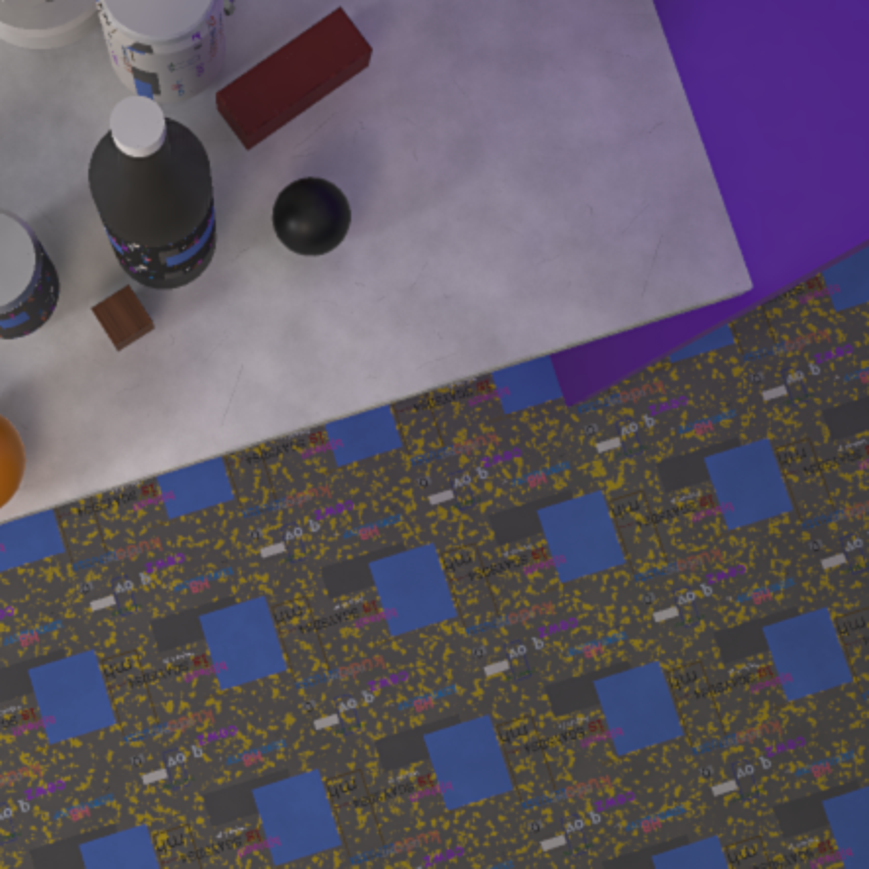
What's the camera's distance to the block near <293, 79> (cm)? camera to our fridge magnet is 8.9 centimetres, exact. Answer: 116.3
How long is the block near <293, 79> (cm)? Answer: 11.5
